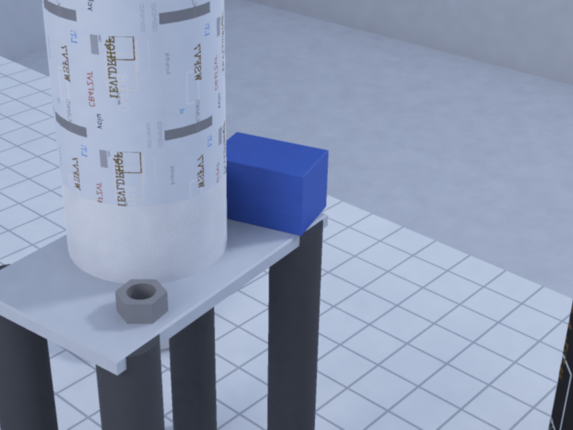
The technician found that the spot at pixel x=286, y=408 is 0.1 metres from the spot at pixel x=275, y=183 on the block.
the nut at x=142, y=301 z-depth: 0.299 metres.
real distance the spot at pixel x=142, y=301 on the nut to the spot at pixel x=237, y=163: 0.07 metres.
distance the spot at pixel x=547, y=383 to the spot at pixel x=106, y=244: 0.266 metres.
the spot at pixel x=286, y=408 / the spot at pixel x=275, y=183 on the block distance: 0.1 metres.
